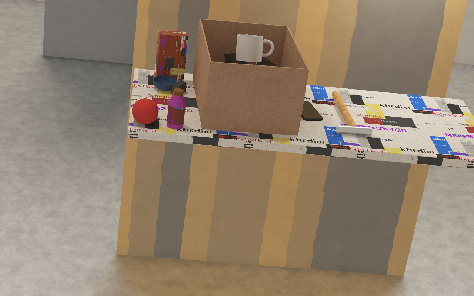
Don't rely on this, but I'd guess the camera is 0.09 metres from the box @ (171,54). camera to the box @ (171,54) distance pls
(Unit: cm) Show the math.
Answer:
Real size ≈ 9.8 cm
Opposite edges: (156, 54), (185, 57)
Size in pixels = √((185 - 156)² + (57 - 54)²) = 29 px
Focal length ≈ 990 px
Distance = focal length · real size / size in pixels = 990 · 9.8 / 29 = 334.6 cm
